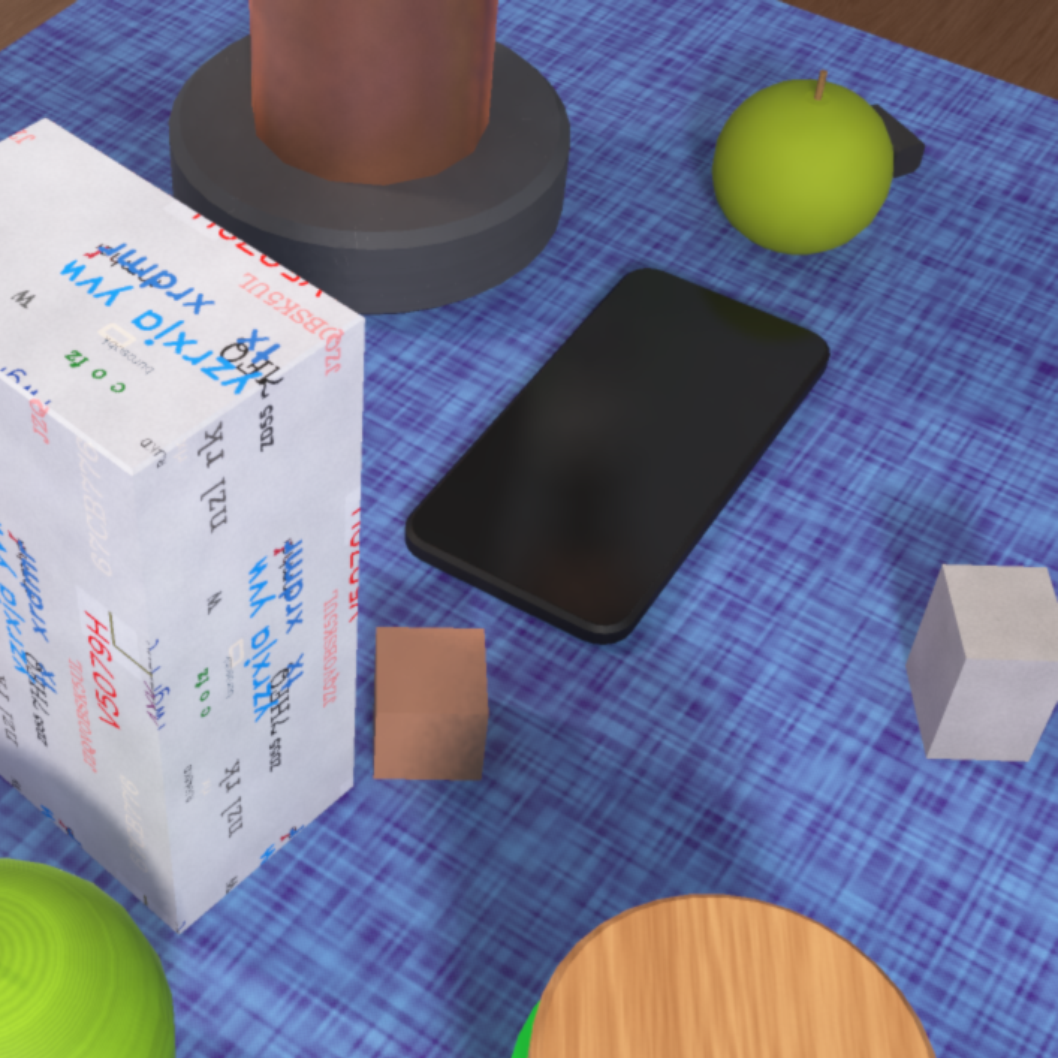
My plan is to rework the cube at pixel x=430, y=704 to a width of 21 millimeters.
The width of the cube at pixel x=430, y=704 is 29 millimeters.
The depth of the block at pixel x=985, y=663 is 478 millimeters.
